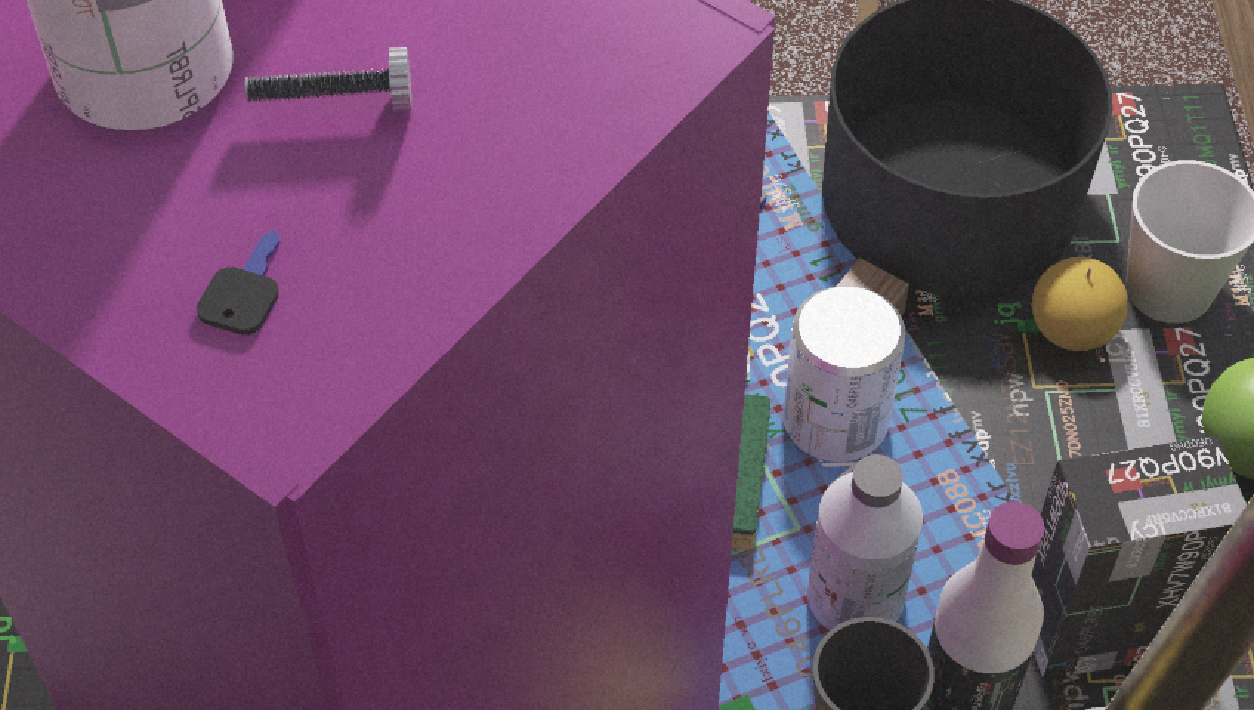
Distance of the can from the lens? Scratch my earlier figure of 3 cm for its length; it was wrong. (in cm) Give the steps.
Actual span ≈ 12.3 cm
Opposite edges: (832, 460), (854, 287)
Span in the image = √((854 - 832)² + (460 - 287)²) = 174 px
Focal length ≈ 2050 px
Depth = focal length · actual span / span in the image = 2050 · 12.3 / 174 = 144.9 cm
